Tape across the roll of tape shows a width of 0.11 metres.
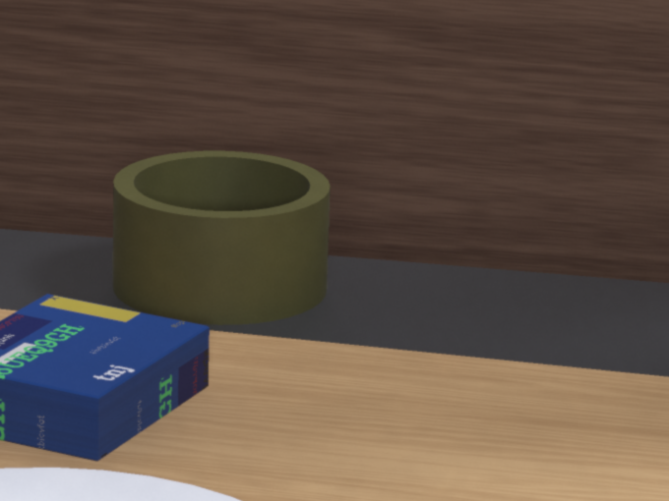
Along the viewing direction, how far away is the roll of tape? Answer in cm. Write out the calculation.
Real size ~ 11.0 cm (given)
Edges: (114, 237), (328, 239)
Apparent size = sqrt((328 - 114)**2 + (239 - 237)**2) = 214 px
Focal length ~ 3230 px
Distance = focal length * real size / apparent size = 3230 * 11.0 / 214 = 166.0 cm
